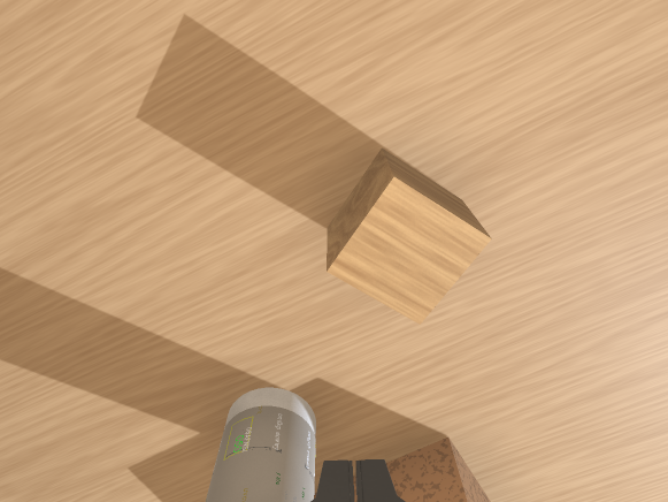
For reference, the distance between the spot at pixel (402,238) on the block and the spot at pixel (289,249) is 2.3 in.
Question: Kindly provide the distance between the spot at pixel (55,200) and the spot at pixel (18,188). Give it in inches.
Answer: 0.5

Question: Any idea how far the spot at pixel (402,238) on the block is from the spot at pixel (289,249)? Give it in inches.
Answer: 2.3

